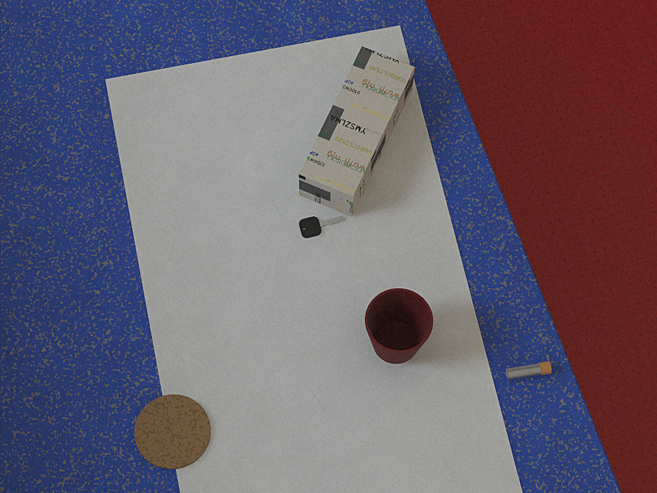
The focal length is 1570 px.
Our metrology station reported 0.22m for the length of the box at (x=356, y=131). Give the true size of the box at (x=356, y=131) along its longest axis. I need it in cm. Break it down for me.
Actual size ~ 22.0 cm, as given
No estimate is needed, so the answer is 22.0 cm.
